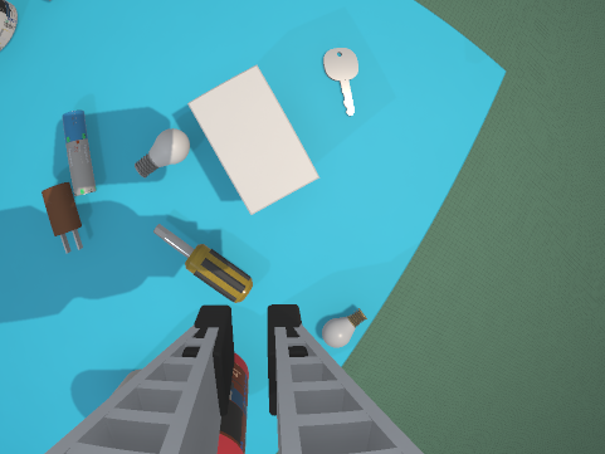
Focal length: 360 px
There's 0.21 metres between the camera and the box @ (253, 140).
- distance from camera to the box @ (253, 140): 0.21 metres
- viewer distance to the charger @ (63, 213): 0.26 metres
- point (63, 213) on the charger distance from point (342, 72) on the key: 0.27 metres
